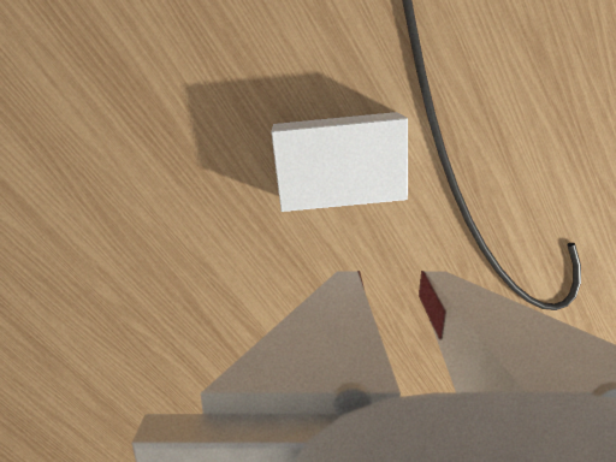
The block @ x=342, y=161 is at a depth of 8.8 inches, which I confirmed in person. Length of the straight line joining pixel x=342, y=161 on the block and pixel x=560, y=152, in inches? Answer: 5.4
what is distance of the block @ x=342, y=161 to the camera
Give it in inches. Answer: 8.8
